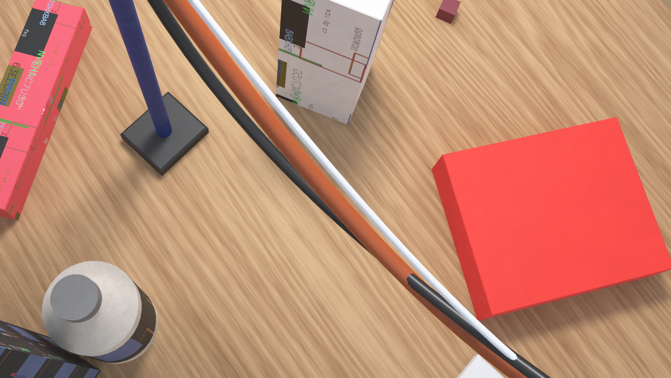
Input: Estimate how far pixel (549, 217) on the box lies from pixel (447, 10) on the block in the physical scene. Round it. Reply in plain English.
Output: Straight line: 0.23 metres.
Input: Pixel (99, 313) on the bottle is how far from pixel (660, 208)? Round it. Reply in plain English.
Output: They're about 0.53 metres apart.
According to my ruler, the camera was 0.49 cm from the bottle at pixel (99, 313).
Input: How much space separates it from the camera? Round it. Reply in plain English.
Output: It looks closer to 0.49 metres, so I'd double-check that 0.49 cm.
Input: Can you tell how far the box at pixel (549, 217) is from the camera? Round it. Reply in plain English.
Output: Close to 0.65 metres.
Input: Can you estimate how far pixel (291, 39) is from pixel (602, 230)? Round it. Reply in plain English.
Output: Roughly 0.32 metres.
